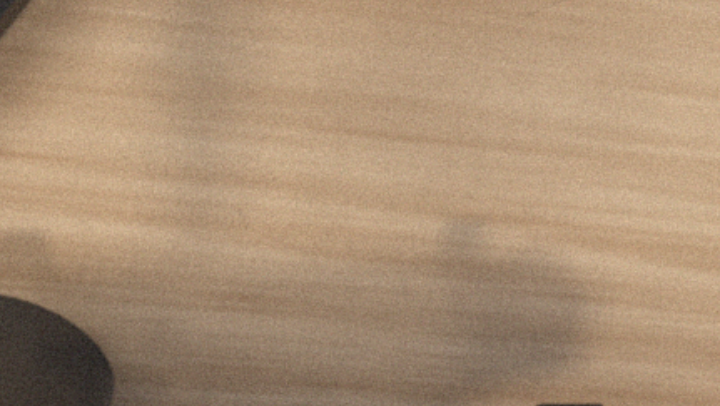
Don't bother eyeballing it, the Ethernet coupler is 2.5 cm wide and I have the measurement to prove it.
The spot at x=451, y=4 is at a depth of 12.2 cm.
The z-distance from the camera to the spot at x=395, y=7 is 12.1 cm.
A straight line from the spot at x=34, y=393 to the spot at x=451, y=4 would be 11.9 cm long.
